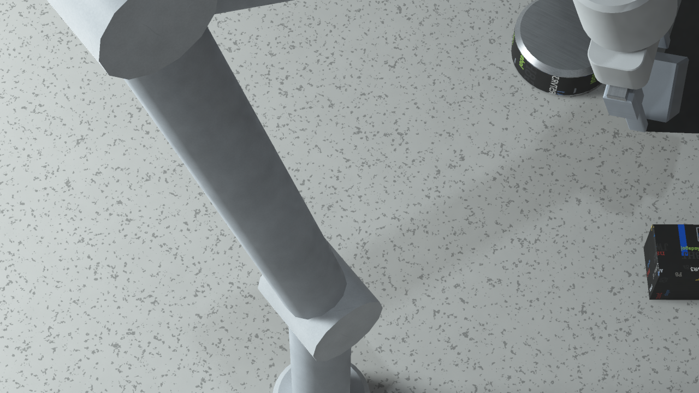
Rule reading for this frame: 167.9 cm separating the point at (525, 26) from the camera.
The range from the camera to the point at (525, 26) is 167.9 cm.
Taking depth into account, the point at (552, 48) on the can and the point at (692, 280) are 30.9 cm apart.
